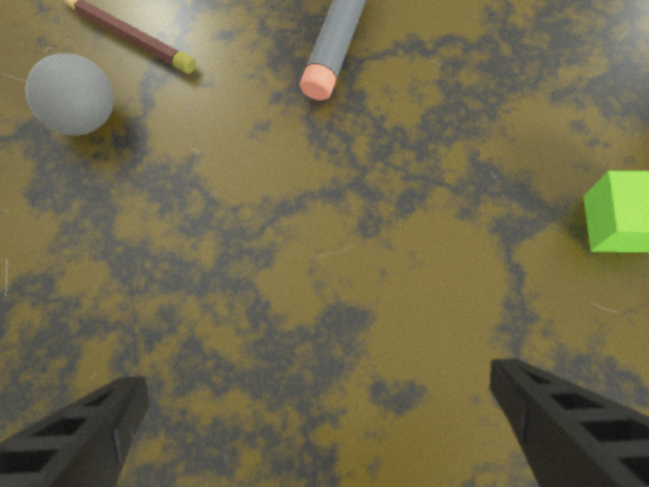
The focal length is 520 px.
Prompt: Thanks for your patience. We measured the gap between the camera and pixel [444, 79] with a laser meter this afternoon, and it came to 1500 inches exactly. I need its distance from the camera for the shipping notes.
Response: It looks closer to 10.8 inches, so I'd double-check that 1500 inches.

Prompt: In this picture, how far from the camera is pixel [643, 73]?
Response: About 10.6 inches from the camera.

